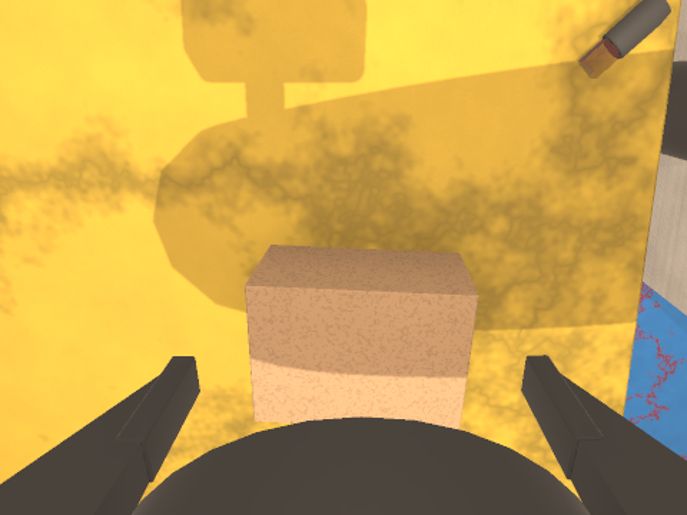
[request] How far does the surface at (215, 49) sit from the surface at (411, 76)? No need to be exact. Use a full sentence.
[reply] As the crow flies, the surface at (411, 76) to the surface at (215, 49) is 10 centimeters.
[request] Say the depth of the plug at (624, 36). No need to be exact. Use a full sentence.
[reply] The depth of the plug at (624, 36) is 21 centimeters.
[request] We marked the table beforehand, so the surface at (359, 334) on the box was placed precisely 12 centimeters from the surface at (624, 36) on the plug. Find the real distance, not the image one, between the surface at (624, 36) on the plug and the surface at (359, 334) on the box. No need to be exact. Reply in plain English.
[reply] Straight-line distance, the surface at (624, 36) on the plug to the surface at (359, 334) on the box: 12 centimeters.
